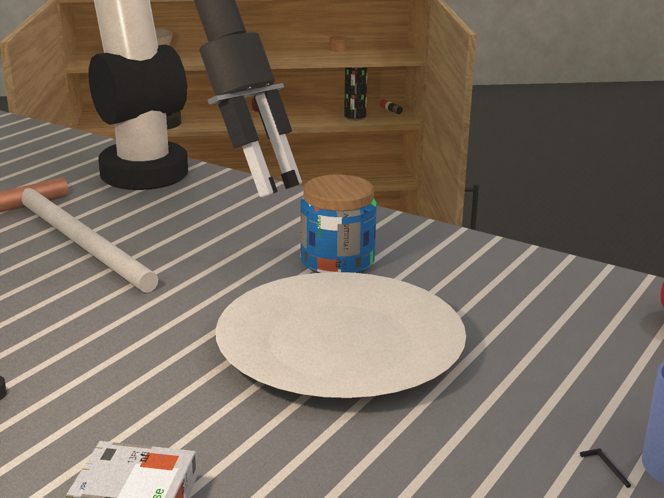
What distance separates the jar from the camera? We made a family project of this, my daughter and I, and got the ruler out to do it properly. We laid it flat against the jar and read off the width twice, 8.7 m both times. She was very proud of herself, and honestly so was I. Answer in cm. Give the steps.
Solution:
8.7 m can't be right, so I'll go by the picture.
True span: about 8.7 cm
Edge pixels: (301, 223), (375, 223)
Apparent span = 375 - 301 = 74 px
Focal length: about 960 px
Distance = focal length * true span / apparent span = 960 * 8.7 / 74 = 112.9 cm
